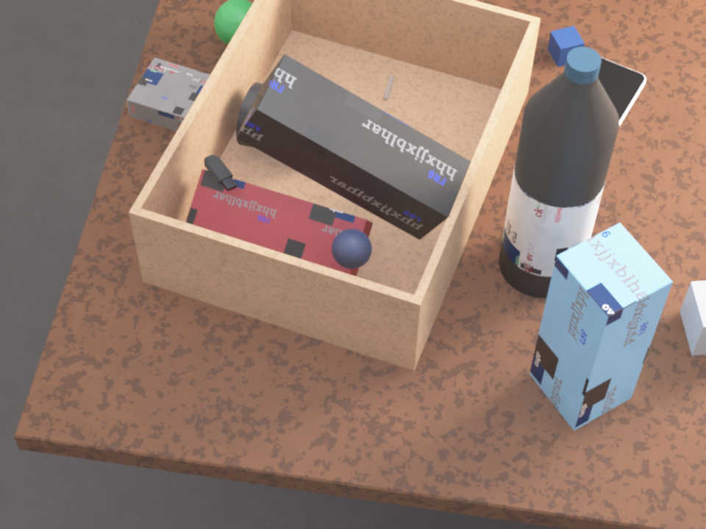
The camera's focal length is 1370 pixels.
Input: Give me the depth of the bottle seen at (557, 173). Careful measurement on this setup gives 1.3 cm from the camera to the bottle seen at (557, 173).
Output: 1.3 cm can't be right. It looks like about 1.26 m.
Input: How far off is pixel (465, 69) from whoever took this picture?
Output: About 1.58 m.
